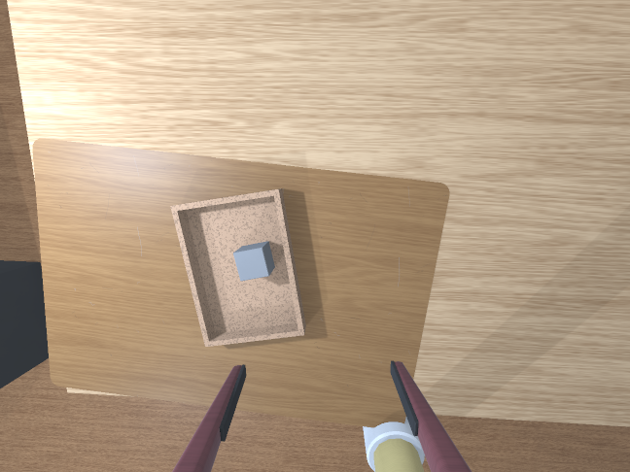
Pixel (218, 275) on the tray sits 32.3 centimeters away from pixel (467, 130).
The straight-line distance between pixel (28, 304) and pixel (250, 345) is 112 centimeters.
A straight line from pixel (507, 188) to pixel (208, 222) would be 33.6 centimeters long.
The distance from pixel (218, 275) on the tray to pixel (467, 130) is 32.3 centimeters.
